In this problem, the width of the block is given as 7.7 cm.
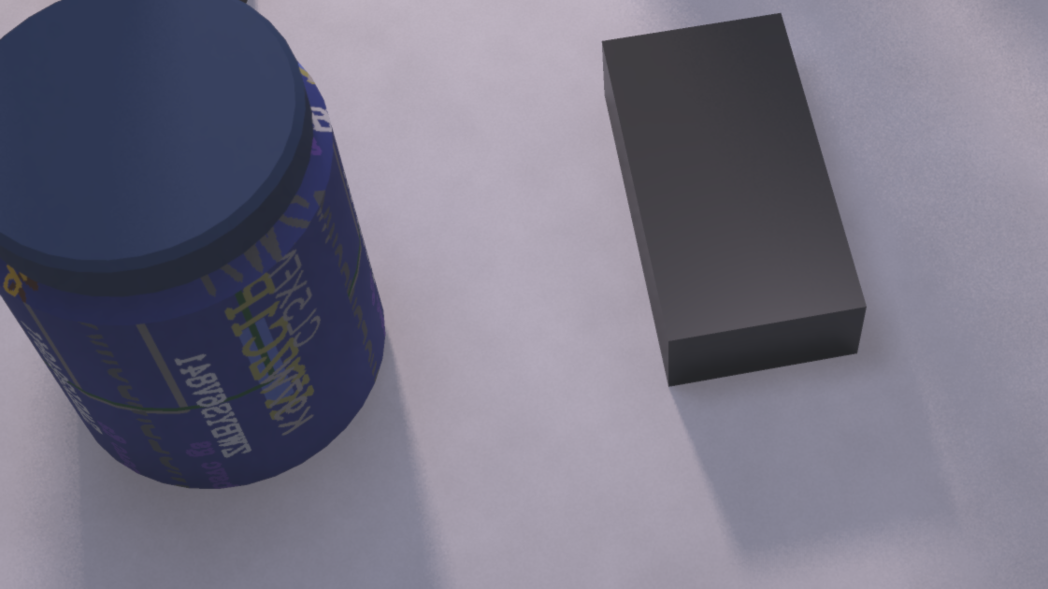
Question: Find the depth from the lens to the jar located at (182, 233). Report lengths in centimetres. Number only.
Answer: 52.9

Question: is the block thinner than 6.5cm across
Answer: no

